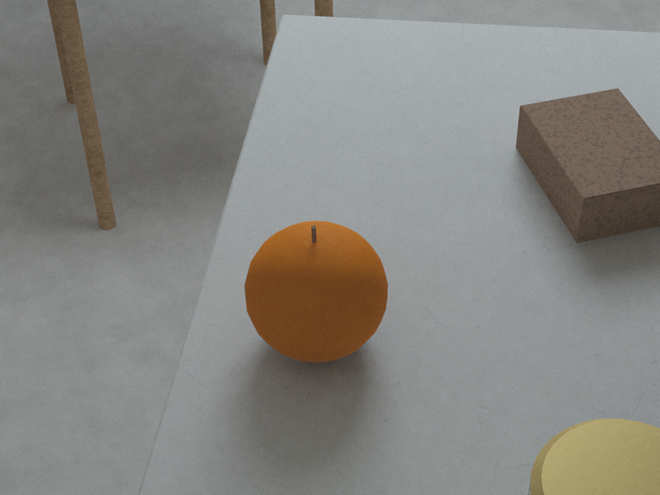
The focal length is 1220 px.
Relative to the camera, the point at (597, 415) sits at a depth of 64.3 cm.
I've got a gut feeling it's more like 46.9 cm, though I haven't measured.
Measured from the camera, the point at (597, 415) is 64.3 cm away.
